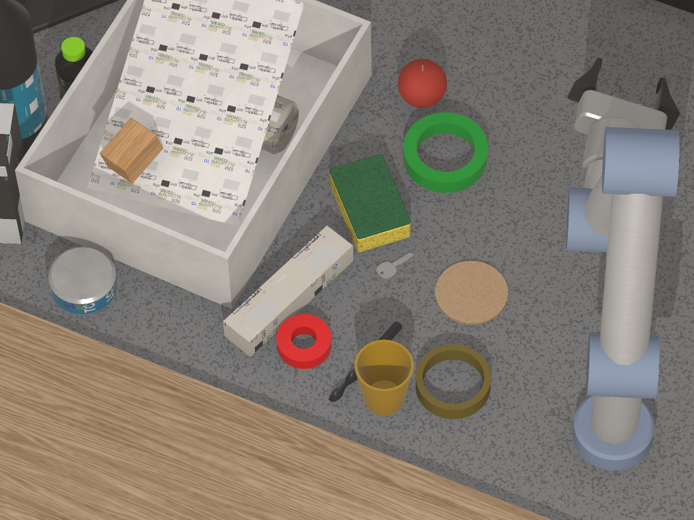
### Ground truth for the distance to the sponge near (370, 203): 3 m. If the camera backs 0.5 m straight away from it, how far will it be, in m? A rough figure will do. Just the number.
3.5

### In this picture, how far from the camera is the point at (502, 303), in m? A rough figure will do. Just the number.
3

